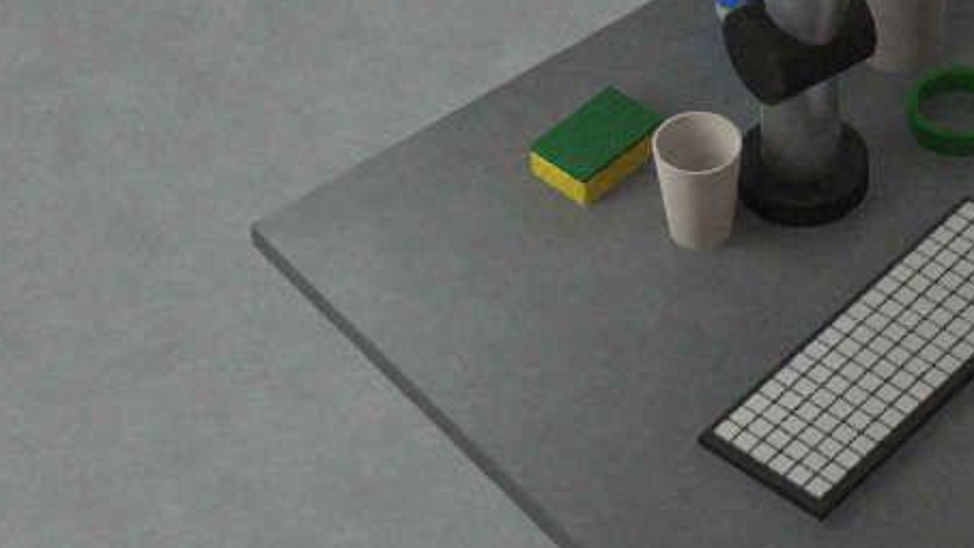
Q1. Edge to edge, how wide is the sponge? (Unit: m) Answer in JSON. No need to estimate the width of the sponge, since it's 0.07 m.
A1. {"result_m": 0.07}

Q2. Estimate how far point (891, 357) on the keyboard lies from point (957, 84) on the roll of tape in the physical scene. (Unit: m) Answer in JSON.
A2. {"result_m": 0.33}

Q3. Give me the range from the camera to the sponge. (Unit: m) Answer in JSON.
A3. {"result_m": 3}

